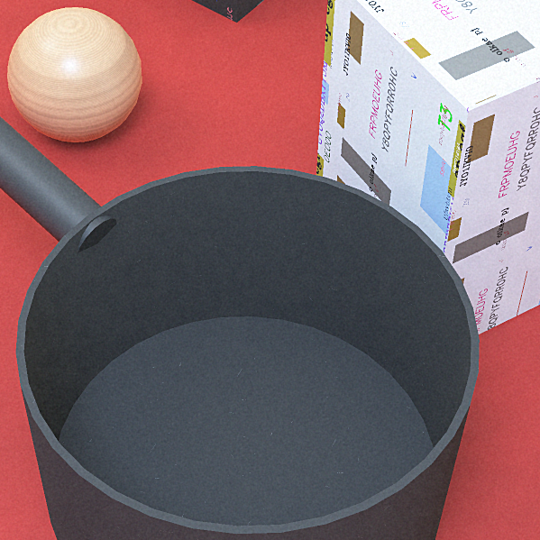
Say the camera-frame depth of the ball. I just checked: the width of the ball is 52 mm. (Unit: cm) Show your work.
Real span = 5.2 cm, as given
Edge pixels: (7, 74), (141, 74)
Span in the image = 141 - 7 = 134 px
Focal length ≈ 1460 px
Distance from the camera = focal length · real span / span in the image = 1460 · 5.2 / 134 = 56.7 cm
